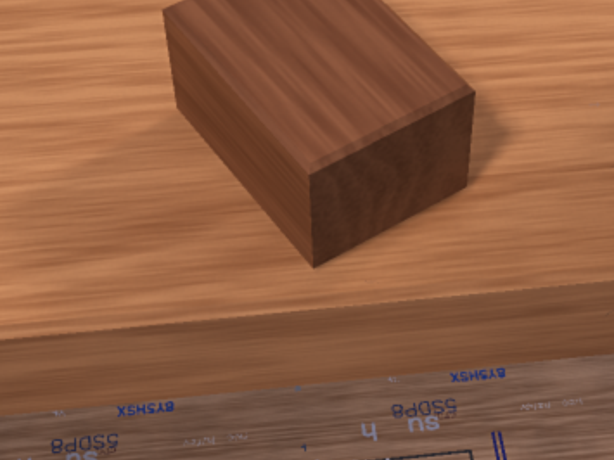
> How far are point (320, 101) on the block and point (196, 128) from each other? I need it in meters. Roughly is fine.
0.04 m
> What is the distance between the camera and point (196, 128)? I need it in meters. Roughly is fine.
0.3 m
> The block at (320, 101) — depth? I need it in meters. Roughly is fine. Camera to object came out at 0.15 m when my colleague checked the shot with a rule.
0.15 m
